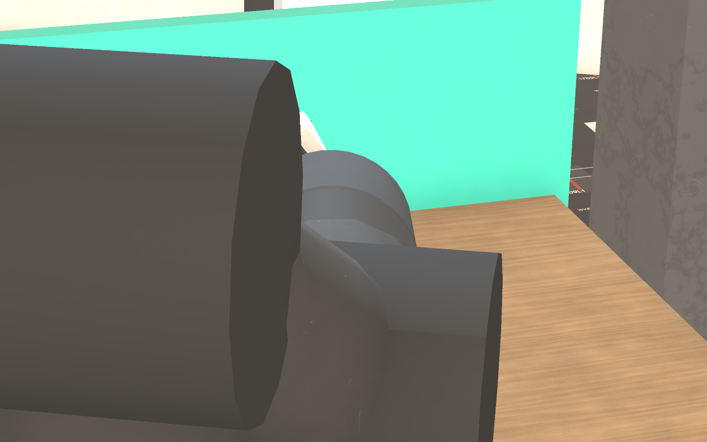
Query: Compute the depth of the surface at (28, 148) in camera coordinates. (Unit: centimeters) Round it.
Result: Maybe 42 cm.
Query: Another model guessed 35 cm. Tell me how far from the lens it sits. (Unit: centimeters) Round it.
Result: Around 42 cm.
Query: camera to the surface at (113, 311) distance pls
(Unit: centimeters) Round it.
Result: Depth: 42 cm.
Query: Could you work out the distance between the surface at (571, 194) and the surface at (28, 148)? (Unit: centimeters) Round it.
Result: It's about 313 cm.
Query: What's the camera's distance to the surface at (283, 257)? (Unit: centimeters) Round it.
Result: The camera is 48 cm from the surface at (283, 257).
